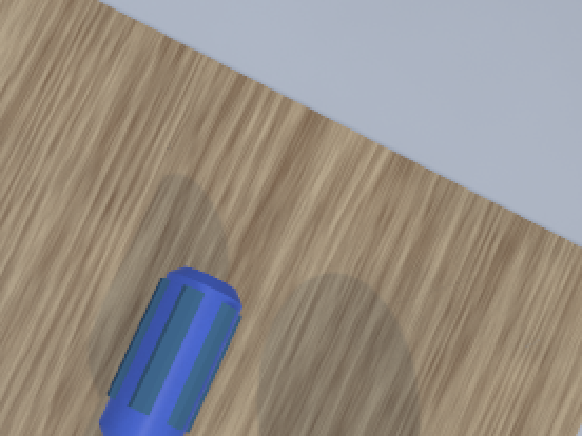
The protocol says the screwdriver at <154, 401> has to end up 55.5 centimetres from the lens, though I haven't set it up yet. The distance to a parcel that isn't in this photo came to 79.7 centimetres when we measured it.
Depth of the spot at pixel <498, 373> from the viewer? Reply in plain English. Depth: 27.6 centimetres.
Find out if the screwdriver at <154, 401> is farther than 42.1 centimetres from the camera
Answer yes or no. no
